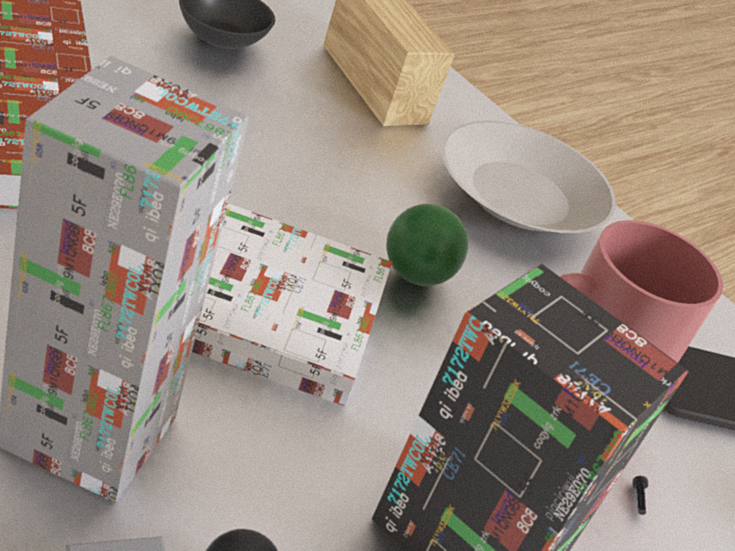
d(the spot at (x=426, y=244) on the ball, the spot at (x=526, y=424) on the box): 0.244 metres
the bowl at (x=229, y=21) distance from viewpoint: 0.955 metres
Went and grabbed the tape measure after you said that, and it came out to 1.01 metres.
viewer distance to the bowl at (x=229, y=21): 1.01 metres
